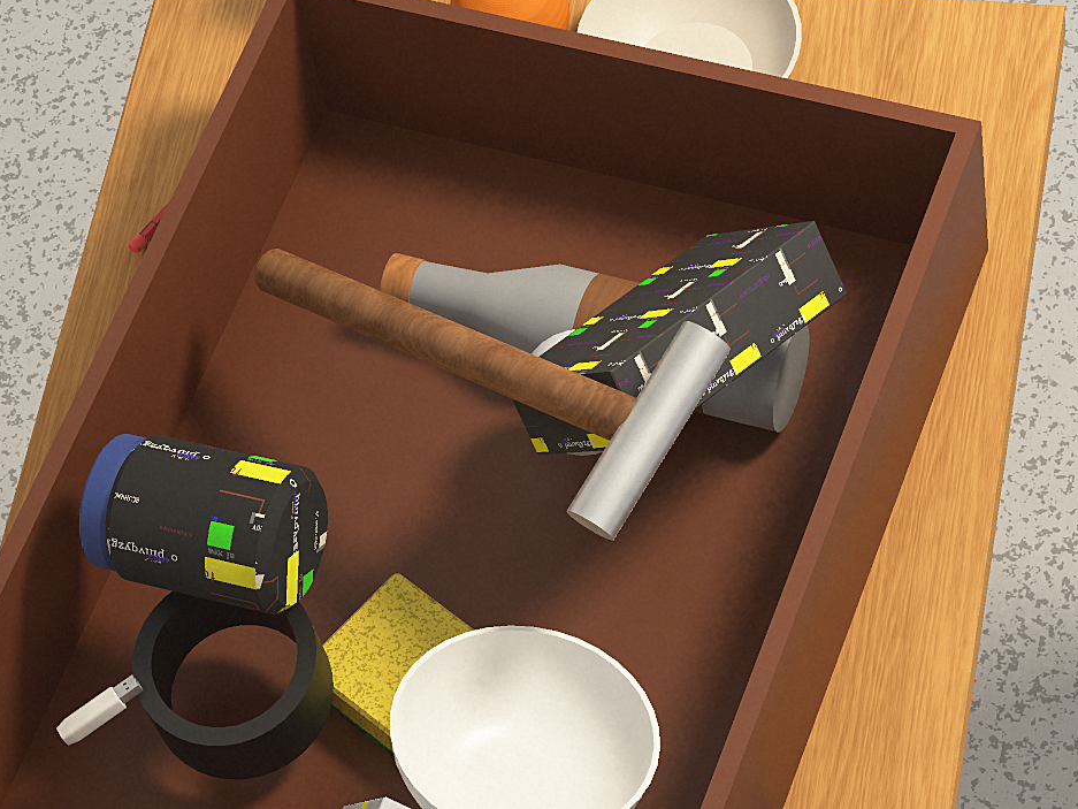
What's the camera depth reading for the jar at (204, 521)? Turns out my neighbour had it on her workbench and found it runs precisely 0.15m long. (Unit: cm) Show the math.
True size = 15.0 cm (as stated)
Edges: (83, 493), (324, 548)
Size in pixels = √((324 − 83)² + (548 − 493)²) = 247 px
Focal length ≈ 4210 px
Depth = focal length × true size / size in pixels = 4210 × 15.0 / 247 = 255.7 cm
